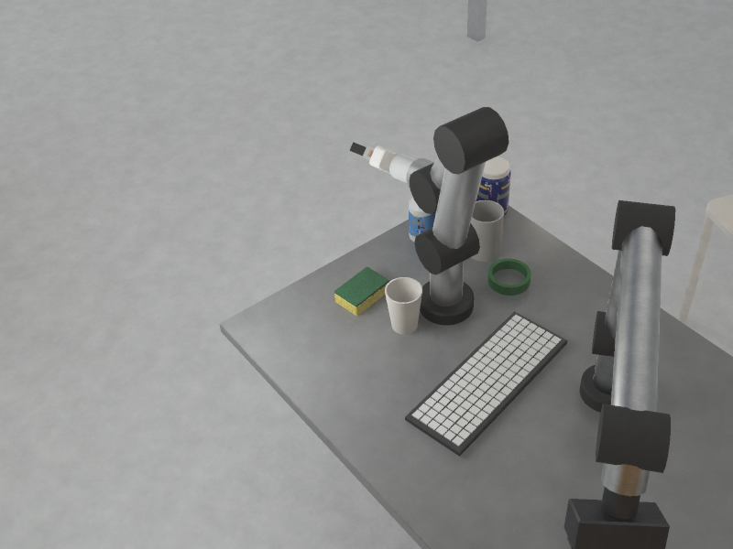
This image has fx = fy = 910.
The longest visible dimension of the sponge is 0.11 metres.
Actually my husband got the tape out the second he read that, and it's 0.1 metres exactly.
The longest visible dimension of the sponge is 0.1 metres.
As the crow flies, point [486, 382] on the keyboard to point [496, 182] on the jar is 0.46 metres.
